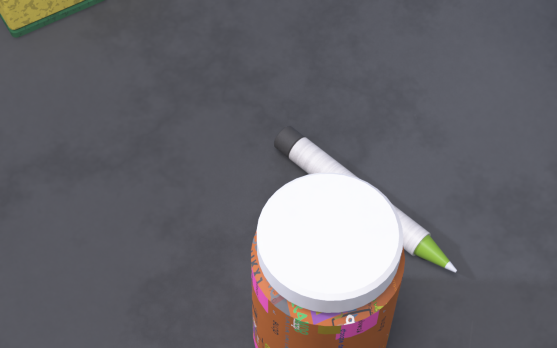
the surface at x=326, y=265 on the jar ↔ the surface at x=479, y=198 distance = 16.2 cm
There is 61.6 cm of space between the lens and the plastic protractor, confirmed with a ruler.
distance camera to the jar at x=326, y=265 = 41.9 cm
